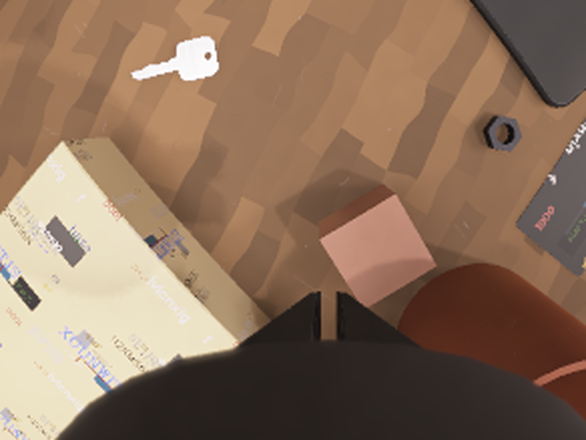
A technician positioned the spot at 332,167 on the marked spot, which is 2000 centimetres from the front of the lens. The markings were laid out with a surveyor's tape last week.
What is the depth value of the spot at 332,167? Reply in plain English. About 22.4 centimetres, going by the photo. Is 2000 centimetres a typo?
